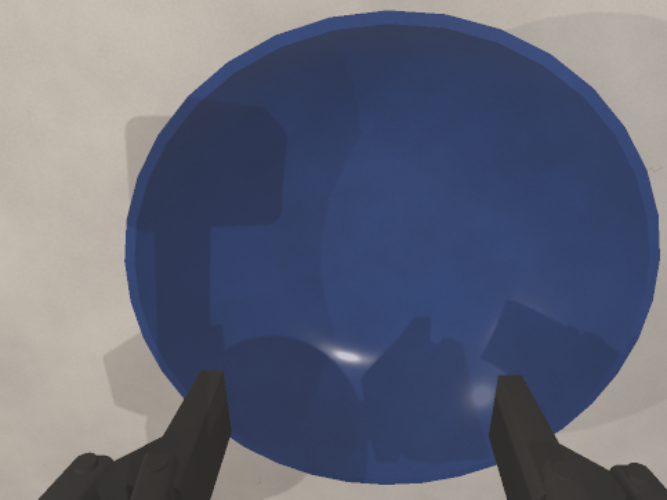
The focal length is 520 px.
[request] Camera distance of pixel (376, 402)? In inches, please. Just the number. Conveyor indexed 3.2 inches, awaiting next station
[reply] 8.3
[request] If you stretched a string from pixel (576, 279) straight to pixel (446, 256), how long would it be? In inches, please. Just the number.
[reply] 1.8
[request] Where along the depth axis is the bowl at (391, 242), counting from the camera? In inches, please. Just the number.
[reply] 7.8
